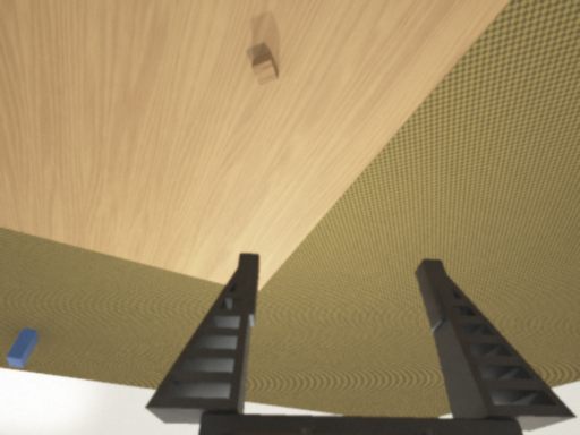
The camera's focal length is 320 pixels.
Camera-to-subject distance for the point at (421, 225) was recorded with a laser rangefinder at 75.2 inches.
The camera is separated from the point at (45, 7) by 13.9 inches.
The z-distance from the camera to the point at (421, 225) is 75.2 inches.
